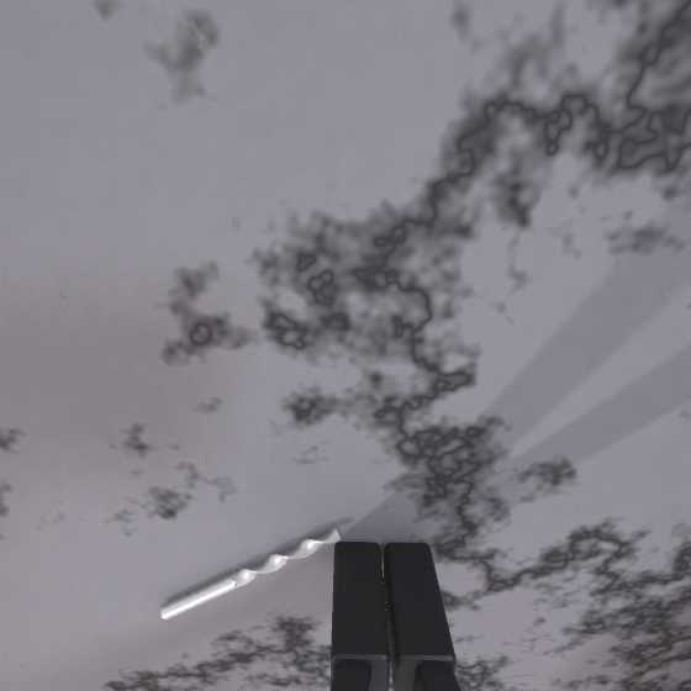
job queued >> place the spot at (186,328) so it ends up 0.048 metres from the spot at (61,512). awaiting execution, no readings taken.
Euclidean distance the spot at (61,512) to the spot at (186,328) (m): 0.058
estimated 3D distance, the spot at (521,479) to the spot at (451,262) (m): 0.052
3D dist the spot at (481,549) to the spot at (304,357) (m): 0.067
